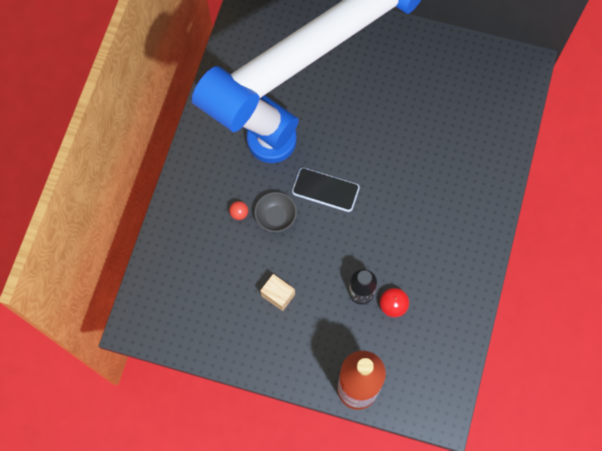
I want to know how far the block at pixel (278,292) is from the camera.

2.08m.

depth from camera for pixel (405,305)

2.07m.

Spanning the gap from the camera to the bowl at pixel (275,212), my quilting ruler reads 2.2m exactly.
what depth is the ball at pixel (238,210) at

2.16m.

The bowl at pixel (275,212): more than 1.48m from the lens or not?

Yes.

